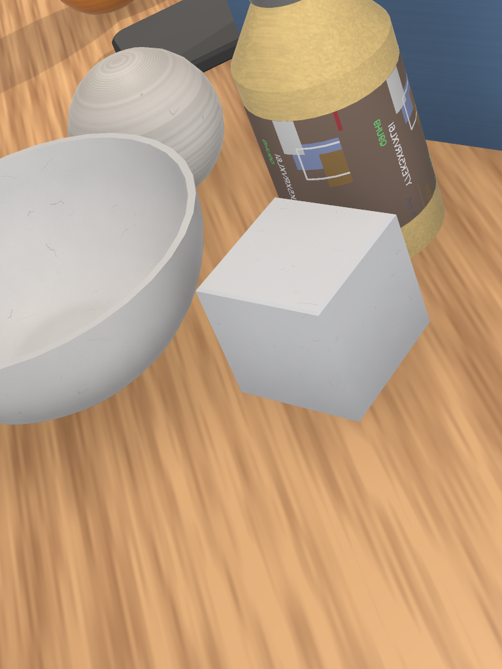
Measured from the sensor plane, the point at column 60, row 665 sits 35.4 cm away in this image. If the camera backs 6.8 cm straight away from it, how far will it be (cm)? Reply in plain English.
That would be 42.2 cm.

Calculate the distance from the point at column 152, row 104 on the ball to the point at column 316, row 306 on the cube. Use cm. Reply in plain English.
13.5 cm

